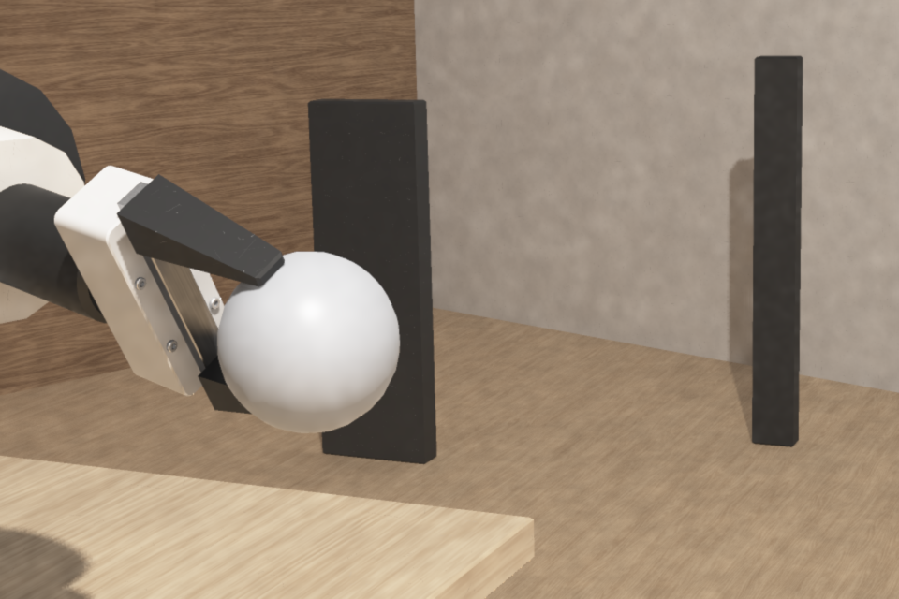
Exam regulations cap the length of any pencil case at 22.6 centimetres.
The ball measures 6.5 centimetres across.
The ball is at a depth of 61.6 centimetres.
